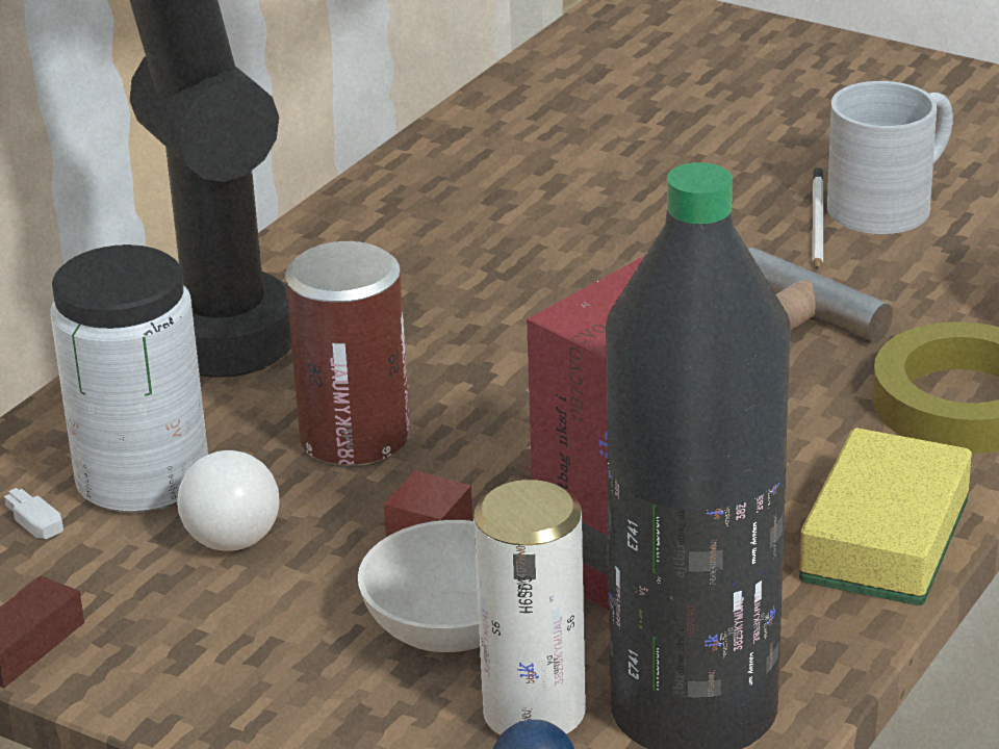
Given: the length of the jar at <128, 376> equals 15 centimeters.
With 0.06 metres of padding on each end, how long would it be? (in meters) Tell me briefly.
It works out to 0.27 metres.
